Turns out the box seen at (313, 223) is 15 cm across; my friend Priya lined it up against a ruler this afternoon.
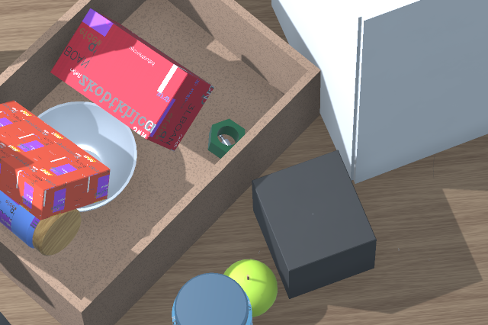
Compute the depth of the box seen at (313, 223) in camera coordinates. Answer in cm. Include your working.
Physical span: about 15.0 cm, as given
Edges: (266, 241), (361, 206)
Apparent span = sqrt((361 - 266)^2 + (241 - 206)^2) = 101 px
Focal length: about 2400 px
Distance from the camera = focal length * physical span / apparent span = 2400 * 15.0 / 101 = 356.4 cm
